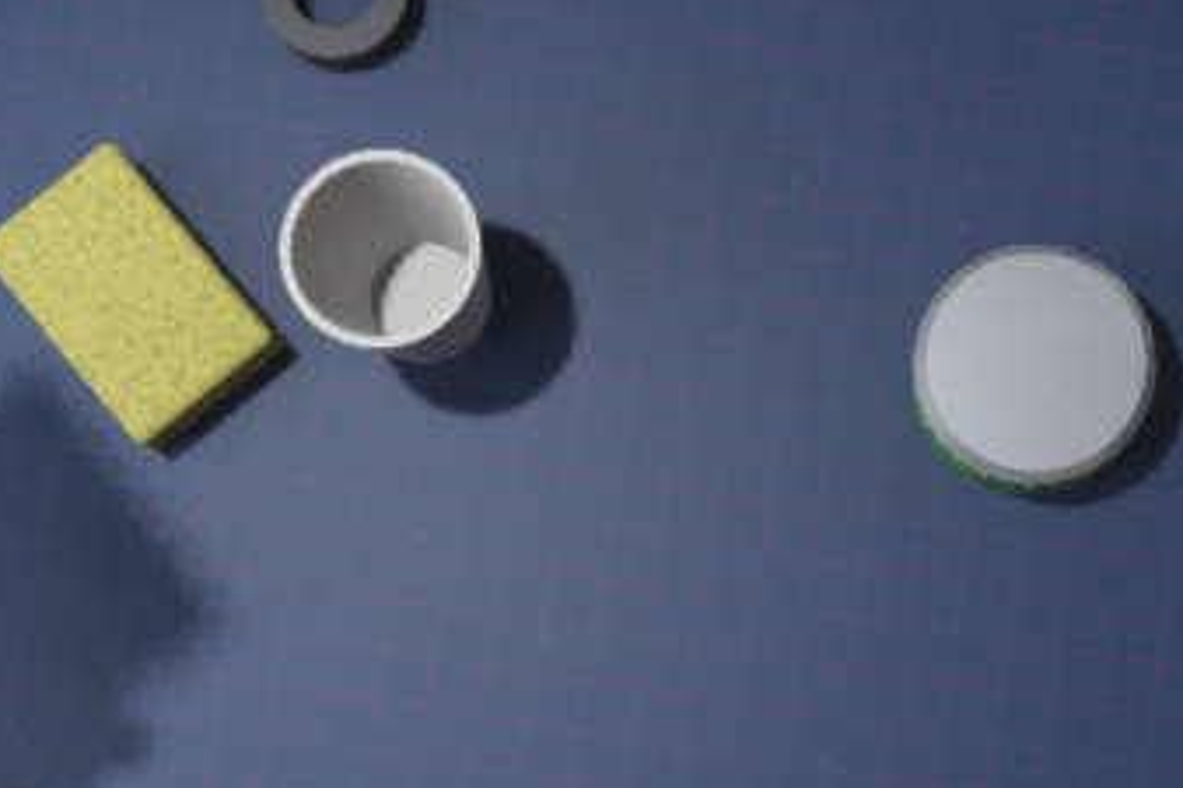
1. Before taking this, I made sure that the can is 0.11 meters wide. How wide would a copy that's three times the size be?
0.33 meters.
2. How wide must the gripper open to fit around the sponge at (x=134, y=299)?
0.08 meters.
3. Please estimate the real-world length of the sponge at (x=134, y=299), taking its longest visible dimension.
0.127 meters.
